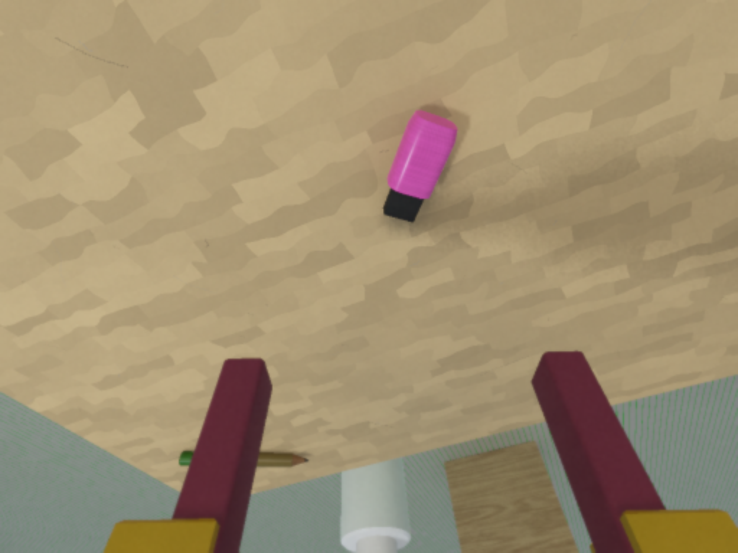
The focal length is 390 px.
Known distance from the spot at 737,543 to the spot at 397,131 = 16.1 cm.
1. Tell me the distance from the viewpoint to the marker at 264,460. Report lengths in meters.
0.331
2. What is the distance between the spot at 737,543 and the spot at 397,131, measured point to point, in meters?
0.161
